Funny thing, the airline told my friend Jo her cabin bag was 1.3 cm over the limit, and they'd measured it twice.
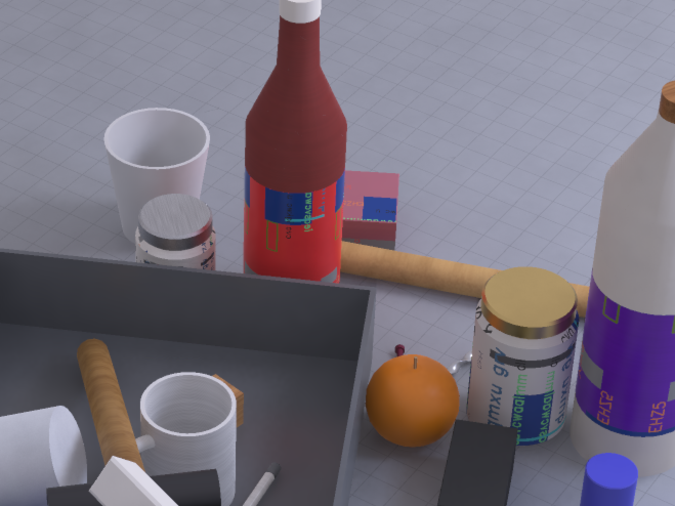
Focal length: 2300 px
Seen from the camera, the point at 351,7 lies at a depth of 219 cm.
